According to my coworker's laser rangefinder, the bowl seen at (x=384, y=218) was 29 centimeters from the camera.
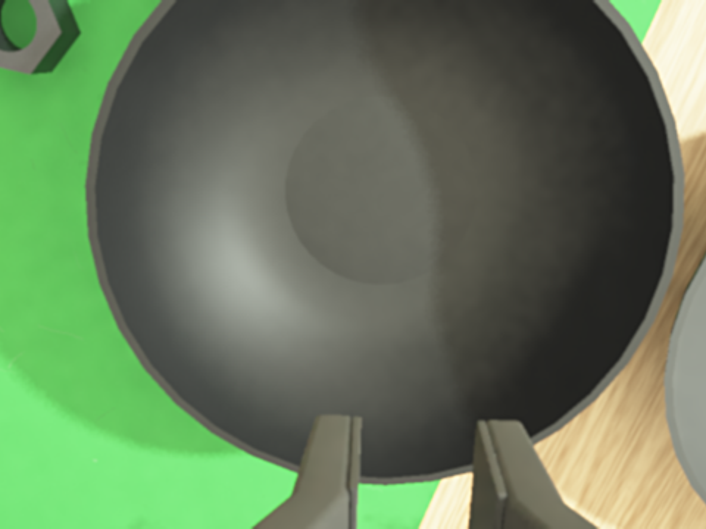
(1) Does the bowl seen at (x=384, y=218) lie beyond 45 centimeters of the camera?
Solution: nope
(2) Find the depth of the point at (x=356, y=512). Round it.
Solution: 11 centimeters
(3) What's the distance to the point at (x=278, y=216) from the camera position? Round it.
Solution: 29 centimeters
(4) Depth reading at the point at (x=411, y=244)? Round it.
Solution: 29 centimeters
